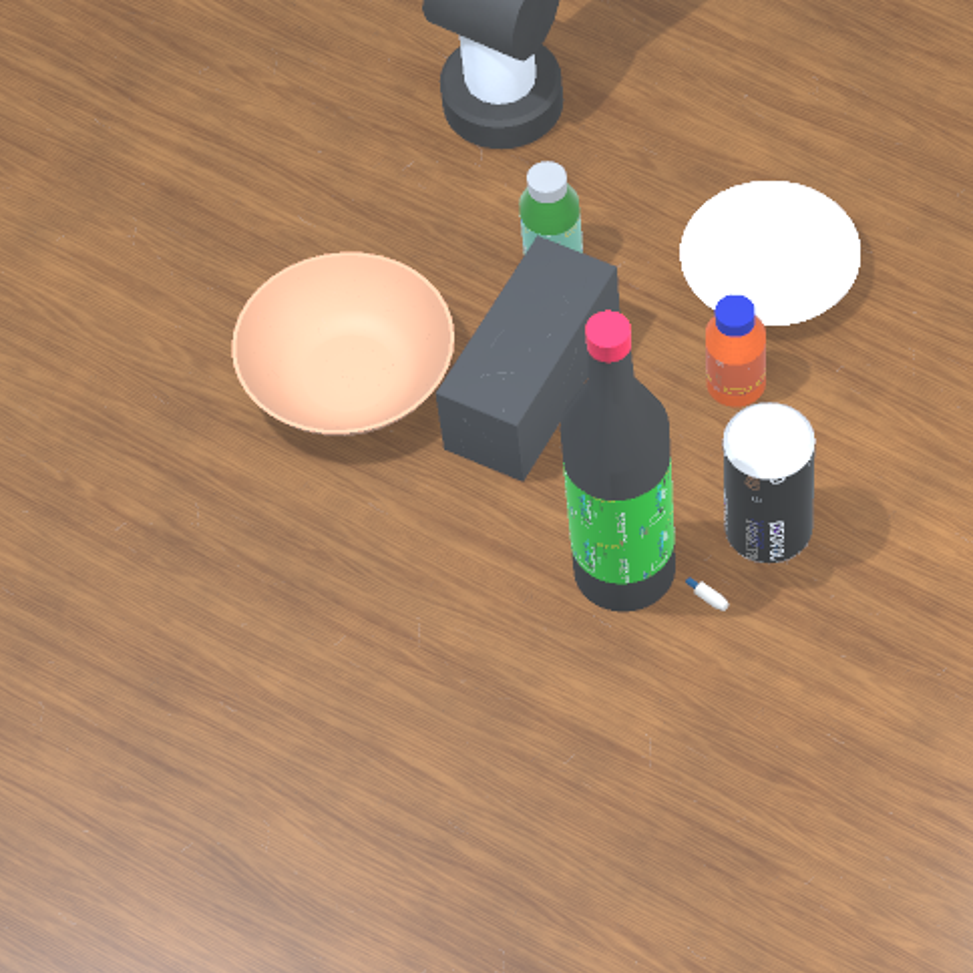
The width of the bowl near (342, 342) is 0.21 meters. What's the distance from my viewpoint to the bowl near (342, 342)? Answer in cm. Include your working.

True span ≈ 21.0 cm (from the question)
Edge pixels: (232, 344), (453, 344)
Span in the image = 453 - 232 = 221 px
Focal length ≈ 3310 px
Distance = focal length · true span / span in the image = 3310 · 21.0 / 221 = 314.5 cm
